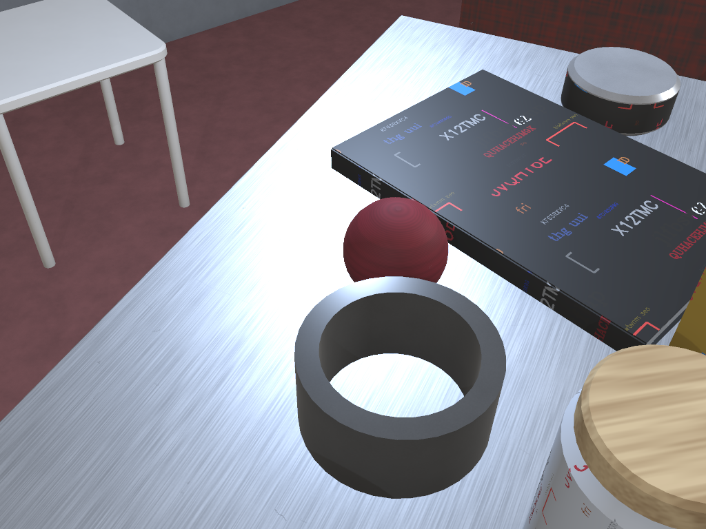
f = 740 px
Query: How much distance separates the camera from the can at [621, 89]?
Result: 55 cm
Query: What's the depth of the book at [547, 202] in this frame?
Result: 47.8 cm
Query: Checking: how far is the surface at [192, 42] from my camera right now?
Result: 268.9 cm
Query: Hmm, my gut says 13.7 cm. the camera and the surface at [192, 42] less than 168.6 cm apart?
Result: No
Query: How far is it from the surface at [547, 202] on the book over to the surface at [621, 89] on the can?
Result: 13.7 cm
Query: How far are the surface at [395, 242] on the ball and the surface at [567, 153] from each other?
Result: 19.2 cm
